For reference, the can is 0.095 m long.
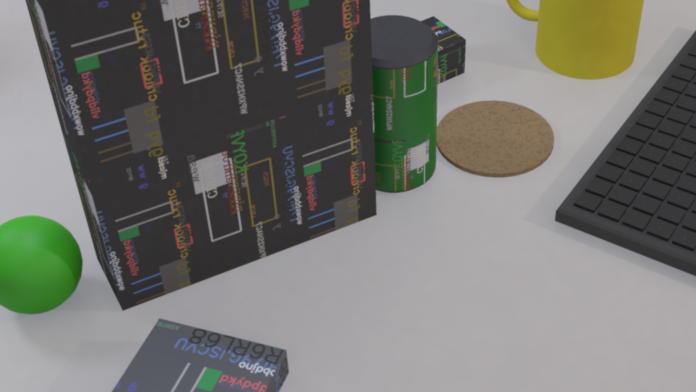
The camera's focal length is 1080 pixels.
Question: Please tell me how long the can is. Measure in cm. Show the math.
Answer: True size: about 9.5 cm, as given
There's nothing to calculate: the length is 9.5 cm.
